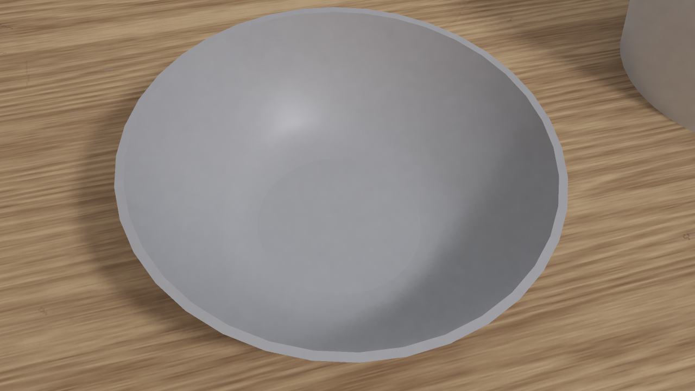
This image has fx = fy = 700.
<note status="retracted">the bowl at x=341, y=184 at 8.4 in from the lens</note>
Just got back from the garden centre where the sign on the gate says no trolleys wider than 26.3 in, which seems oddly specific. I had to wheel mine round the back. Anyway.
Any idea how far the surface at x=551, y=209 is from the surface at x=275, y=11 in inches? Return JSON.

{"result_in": 7.3}

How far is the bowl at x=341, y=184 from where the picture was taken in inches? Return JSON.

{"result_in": 11.2}

